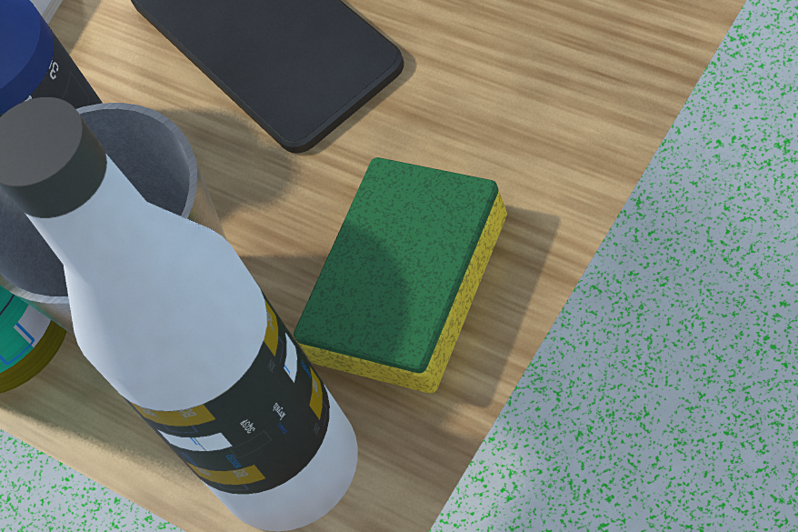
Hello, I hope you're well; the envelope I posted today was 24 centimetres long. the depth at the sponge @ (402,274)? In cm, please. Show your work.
Actual size ≈ 6.2 cm
Edge pixels: (334, 244), (472, 299)
Size in pixels = √((472 − 334)² + (299 − 244)²) = 149 px
Focal length ≈ 1540 px
Distance = focal length × actual size ÷ size in pixels = 1540 × 6.2 ÷ 149 = 64.1 cm
